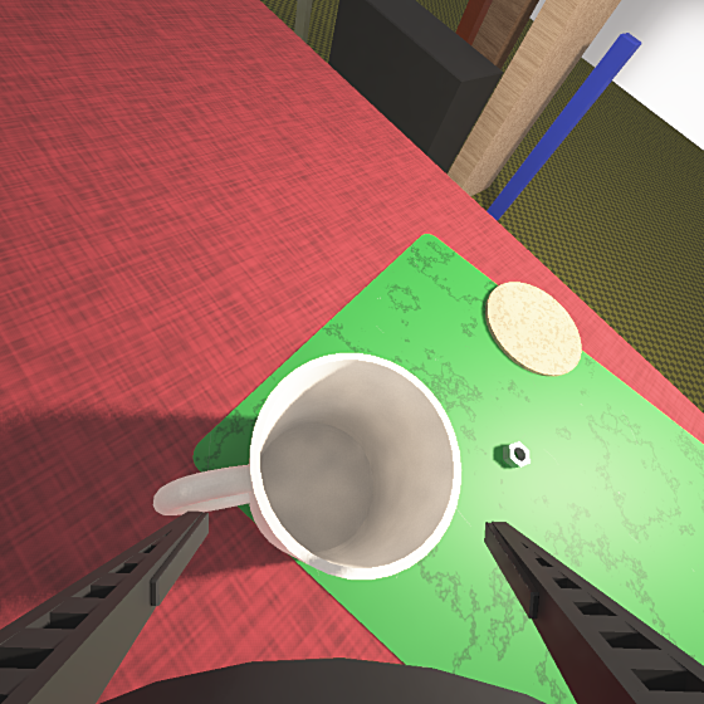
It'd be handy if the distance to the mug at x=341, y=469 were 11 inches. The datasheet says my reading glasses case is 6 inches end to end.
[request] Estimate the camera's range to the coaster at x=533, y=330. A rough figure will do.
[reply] 13 inches
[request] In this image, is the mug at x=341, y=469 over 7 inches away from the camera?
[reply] Yes
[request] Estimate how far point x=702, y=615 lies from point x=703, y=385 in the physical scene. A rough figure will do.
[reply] 76 inches
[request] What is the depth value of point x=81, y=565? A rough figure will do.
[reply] 7 inches
